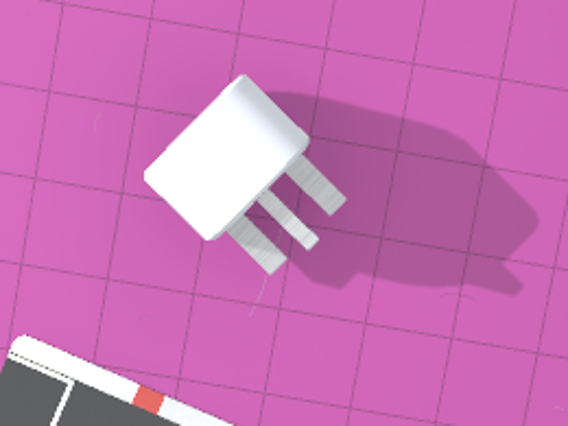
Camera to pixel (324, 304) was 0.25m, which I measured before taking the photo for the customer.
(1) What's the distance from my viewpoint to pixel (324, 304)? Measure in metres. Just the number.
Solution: 0.25
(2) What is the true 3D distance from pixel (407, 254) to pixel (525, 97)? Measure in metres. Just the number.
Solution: 0.039
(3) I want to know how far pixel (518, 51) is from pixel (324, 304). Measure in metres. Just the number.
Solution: 0.063
